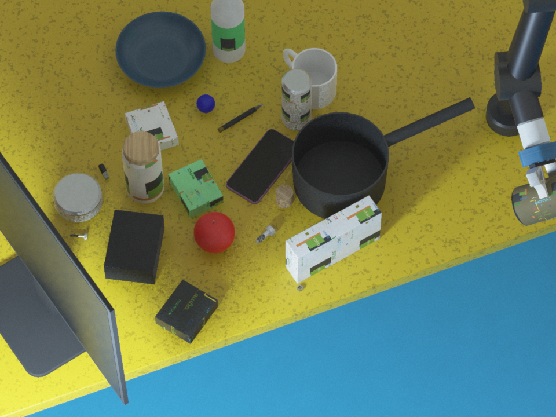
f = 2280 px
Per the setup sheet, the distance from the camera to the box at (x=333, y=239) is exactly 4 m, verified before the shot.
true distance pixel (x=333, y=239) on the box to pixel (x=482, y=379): 0.8 m
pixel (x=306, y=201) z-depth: 4.1 m
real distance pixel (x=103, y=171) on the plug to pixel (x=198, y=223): 0.2 m
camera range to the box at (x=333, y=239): 4 m
